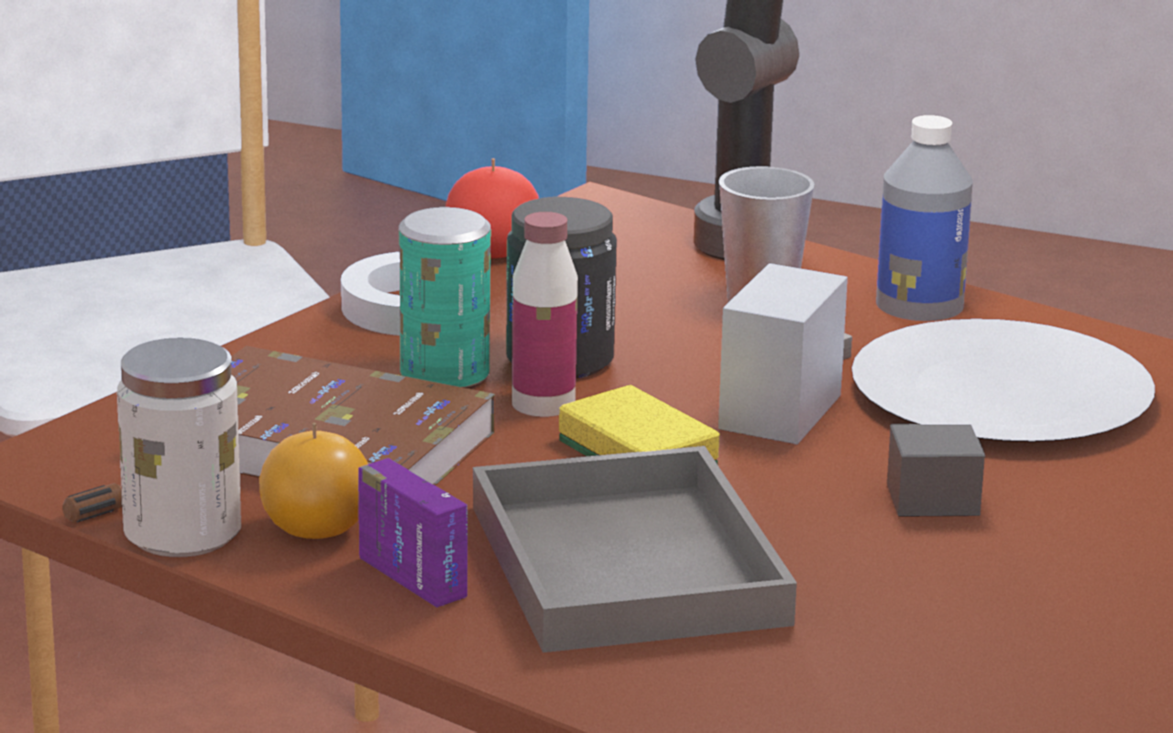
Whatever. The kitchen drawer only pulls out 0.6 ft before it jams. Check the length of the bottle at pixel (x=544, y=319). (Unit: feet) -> Approximately 0.5 ft.
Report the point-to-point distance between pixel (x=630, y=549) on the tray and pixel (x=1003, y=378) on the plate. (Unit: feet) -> Approximately 1.3 ft.
